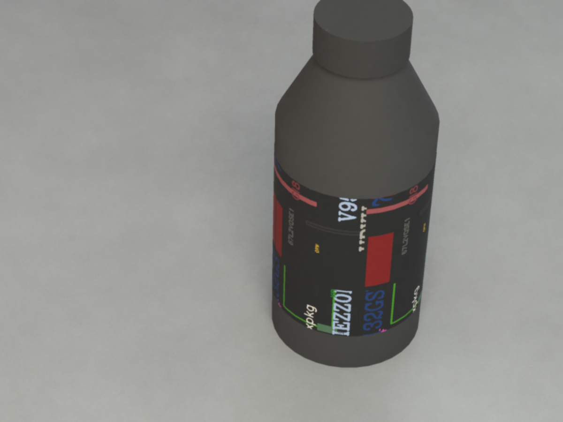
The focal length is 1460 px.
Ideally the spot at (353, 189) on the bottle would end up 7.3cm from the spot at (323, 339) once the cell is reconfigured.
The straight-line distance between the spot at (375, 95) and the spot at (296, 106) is 2.6cm.
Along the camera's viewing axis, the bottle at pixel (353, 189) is 44.9cm out.
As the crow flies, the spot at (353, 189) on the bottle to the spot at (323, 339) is 6.6cm.
